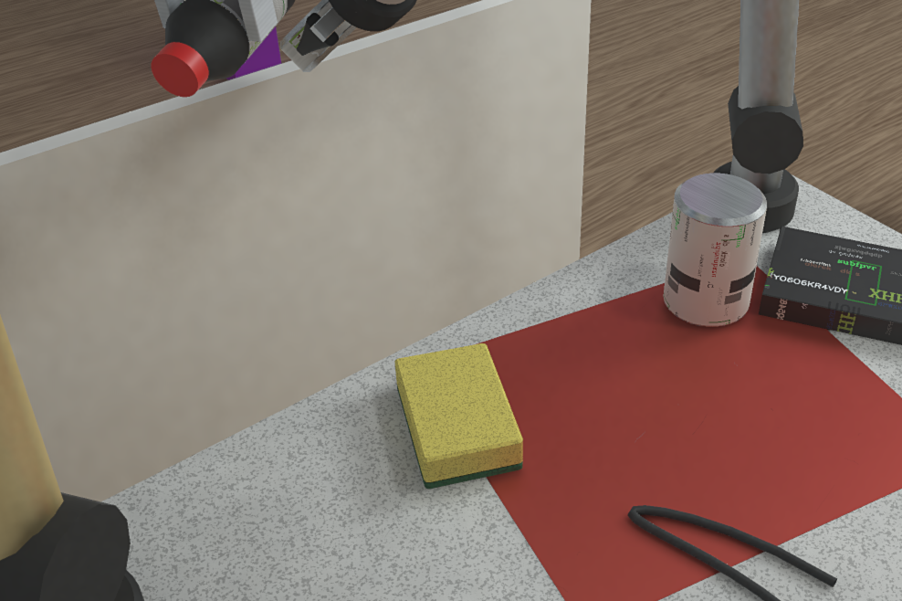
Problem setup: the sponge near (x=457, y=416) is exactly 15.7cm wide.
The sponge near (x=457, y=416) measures 15.7cm across.
